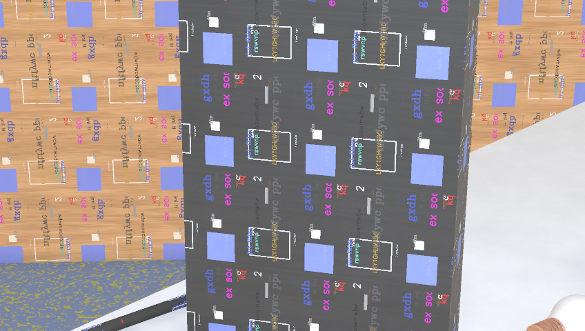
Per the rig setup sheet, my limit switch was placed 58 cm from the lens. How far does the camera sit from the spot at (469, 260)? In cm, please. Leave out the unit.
75.5

